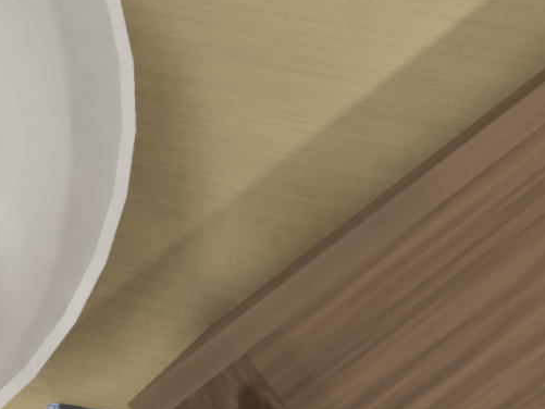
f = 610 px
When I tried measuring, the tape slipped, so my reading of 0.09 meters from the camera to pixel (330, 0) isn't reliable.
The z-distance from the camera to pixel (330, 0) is 0.179 meters.
